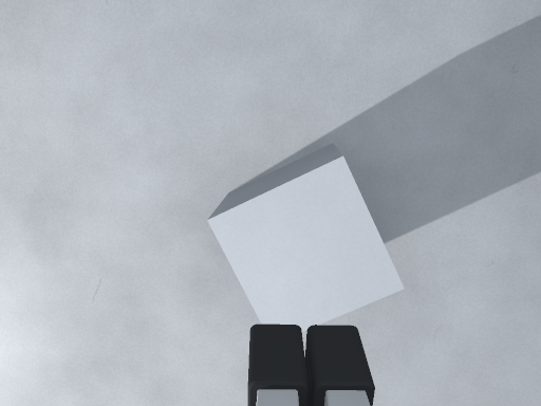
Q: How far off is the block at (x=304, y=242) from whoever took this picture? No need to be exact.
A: About 14cm
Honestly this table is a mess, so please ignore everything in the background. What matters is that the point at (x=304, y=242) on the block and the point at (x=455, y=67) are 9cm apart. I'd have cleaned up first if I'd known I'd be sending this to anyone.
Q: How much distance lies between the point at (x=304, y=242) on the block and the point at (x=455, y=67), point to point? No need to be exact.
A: 9cm
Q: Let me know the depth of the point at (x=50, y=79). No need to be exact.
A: About 19cm
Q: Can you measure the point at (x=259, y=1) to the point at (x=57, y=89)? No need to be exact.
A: About 9cm
